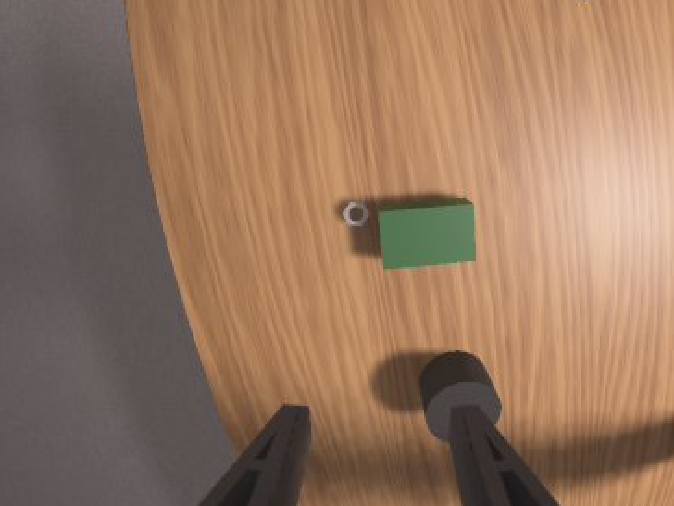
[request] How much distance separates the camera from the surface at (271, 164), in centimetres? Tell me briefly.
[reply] About 32.3 centimeters.
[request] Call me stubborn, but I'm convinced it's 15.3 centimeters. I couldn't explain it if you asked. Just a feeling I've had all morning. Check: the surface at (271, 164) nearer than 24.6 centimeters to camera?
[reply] No.
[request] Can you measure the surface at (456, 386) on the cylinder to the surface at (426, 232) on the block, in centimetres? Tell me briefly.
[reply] Estimated: 10.8 centimeters.
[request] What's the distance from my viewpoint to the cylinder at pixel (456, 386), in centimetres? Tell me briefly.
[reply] 30.6 centimeters.
